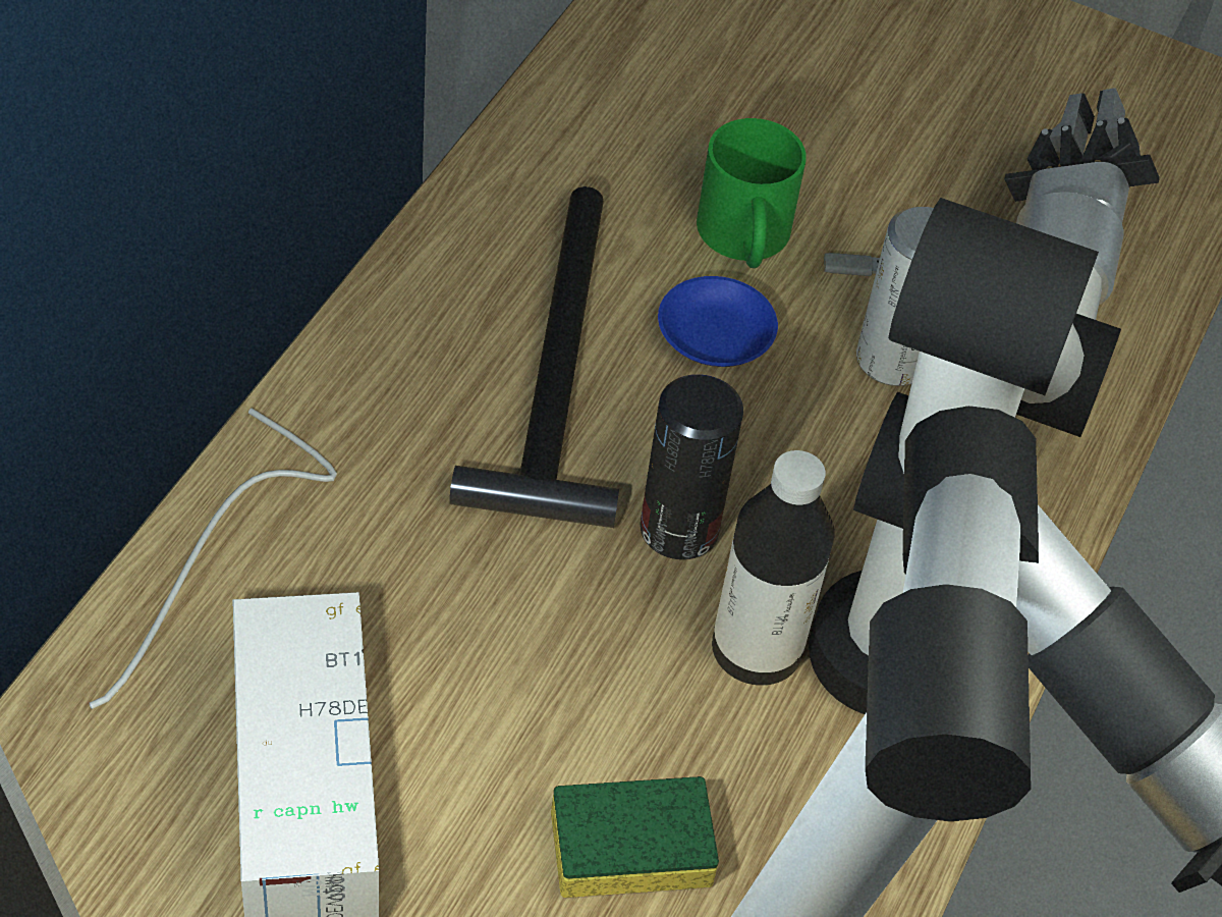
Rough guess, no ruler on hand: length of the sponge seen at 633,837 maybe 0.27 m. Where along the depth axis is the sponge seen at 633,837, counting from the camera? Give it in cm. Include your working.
Real size ≈ 9.5 cm
Edge pixels: (554, 842), (713, 830)
Apparent size = √((713 - 554)² + (842 - 830)²) = 159 px
Focal length ≈ 2230 px
Distance = focal length · real size / apparent size = 2230 · 9.5 / 159 = 133.2 cm
